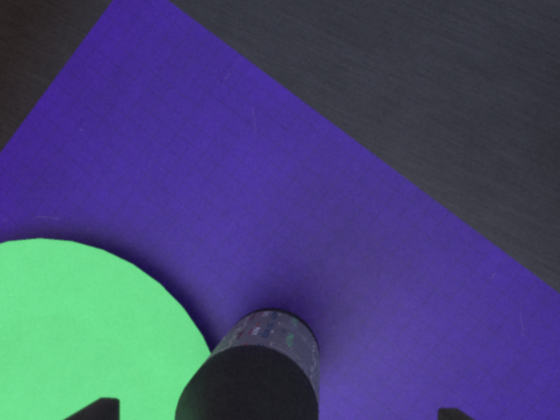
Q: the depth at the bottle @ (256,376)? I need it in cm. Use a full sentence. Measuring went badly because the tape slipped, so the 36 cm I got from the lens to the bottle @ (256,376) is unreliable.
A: The distance from the camera to the bottle @ (256,376) is 26 cm.
